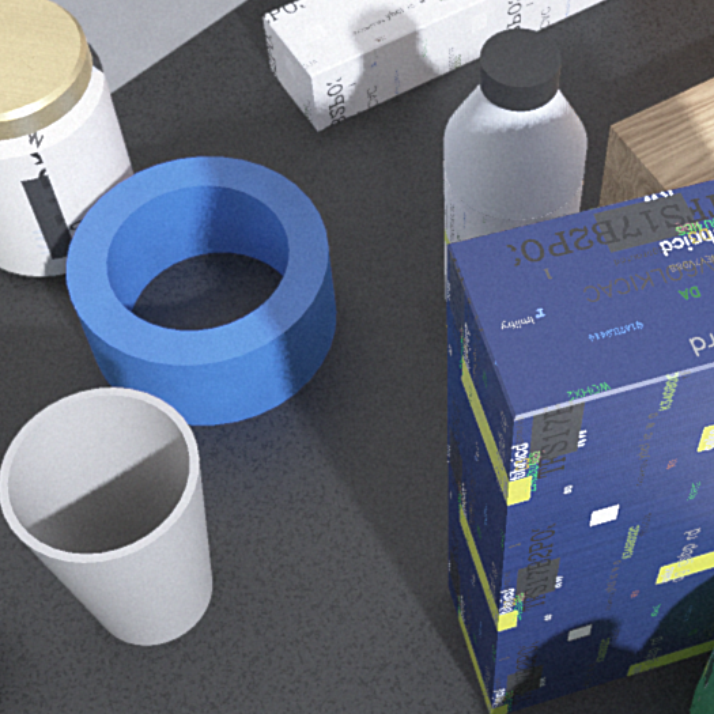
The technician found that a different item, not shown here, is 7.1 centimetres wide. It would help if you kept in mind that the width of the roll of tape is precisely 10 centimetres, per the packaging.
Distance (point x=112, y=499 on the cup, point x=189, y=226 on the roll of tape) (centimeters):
14
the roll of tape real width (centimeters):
10
